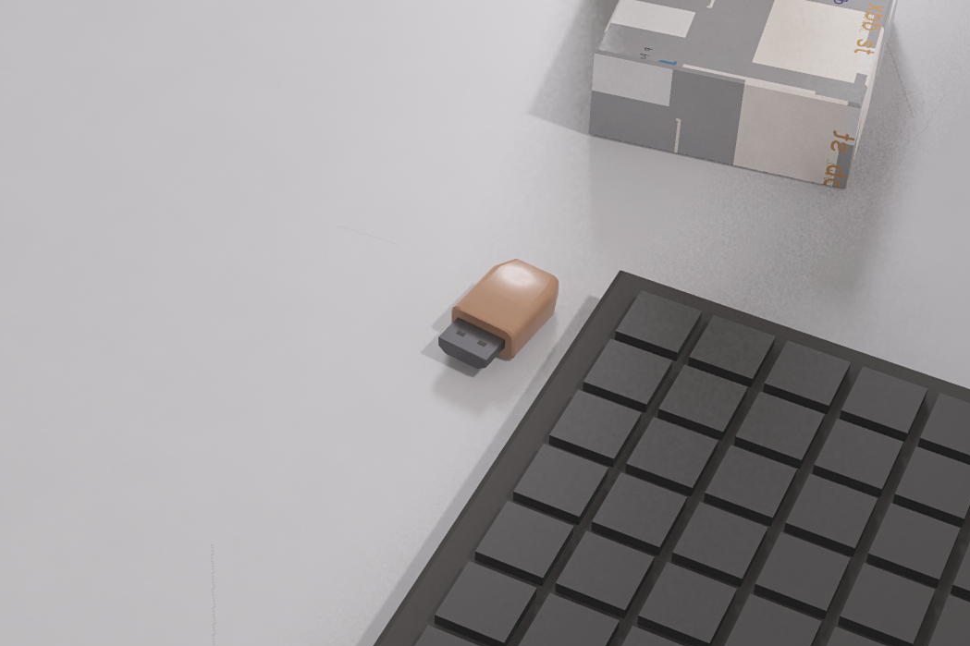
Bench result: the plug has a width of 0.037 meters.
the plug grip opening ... 0.037 meters
